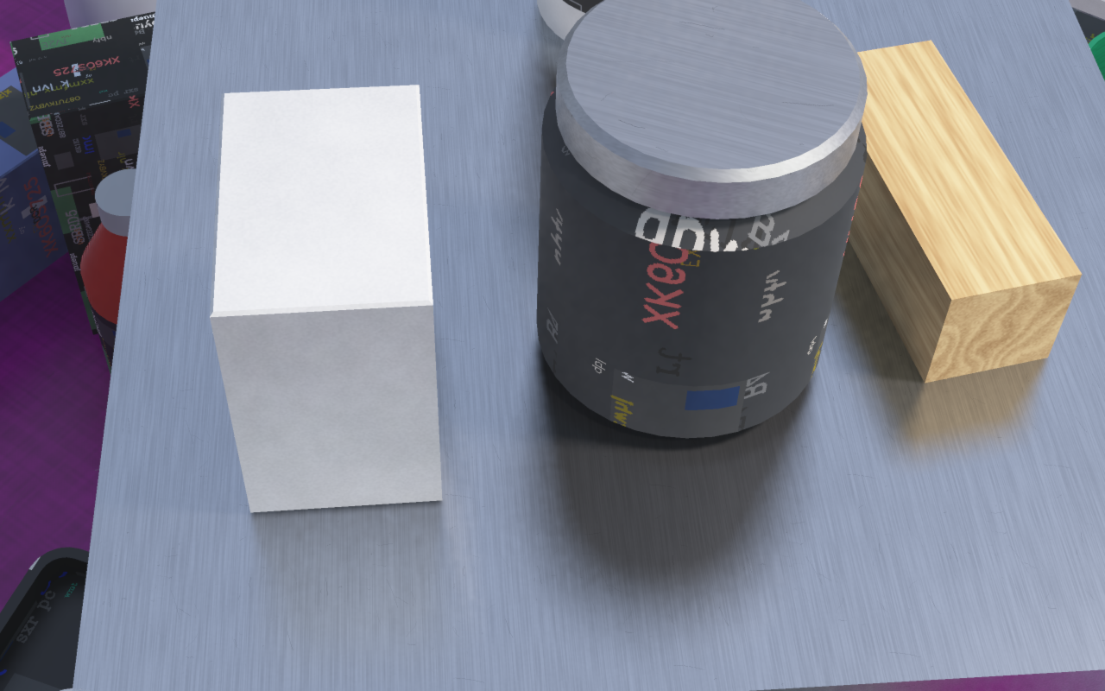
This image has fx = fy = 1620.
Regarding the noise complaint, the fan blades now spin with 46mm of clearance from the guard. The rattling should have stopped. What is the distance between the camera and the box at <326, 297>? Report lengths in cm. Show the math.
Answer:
Real span ≈ 4.6 cm
Edges: (211, 304), (431, 293)
Apparent span = √((431 − 211)² + (304 − 293)²) = 220 px
Distance from the camera = focal length × real span ÷ apparent span = 1620 × 4.6 ÷ 220 = 33.9 cm
